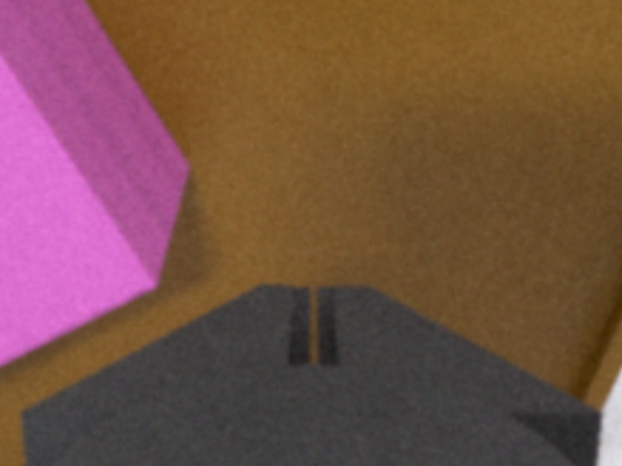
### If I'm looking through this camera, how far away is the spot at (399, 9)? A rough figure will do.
The spot at (399, 9) has a depth from the camera of 26 centimetres.

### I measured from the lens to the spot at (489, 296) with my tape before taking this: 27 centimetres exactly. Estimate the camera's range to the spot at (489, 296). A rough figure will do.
The spot at (489, 296) is at a depth of 27 centimetres.

